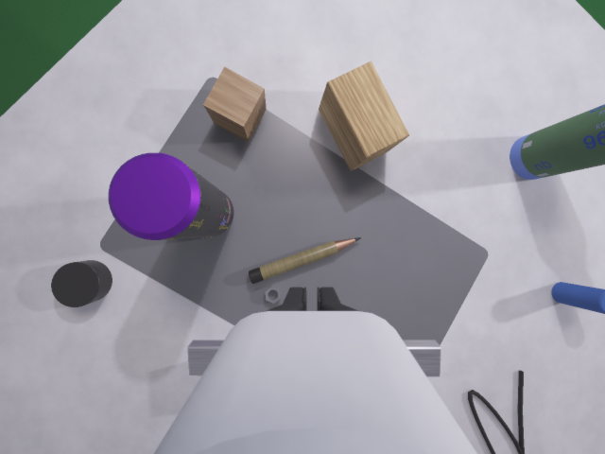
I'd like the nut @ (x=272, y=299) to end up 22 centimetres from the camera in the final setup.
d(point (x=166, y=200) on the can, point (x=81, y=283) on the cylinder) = 18.1 centimetres
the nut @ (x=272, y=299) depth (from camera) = 28.9 centimetres
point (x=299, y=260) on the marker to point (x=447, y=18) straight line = 33.9 centimetres
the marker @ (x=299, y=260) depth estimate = 28.3 centimetres
